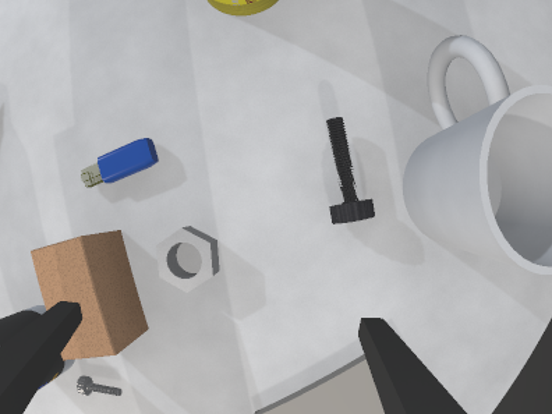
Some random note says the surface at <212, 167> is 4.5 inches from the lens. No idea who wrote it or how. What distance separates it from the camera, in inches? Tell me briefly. Approximately 8.5 inches.
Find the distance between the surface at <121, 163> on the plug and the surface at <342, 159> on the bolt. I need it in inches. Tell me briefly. roughly 5 inches
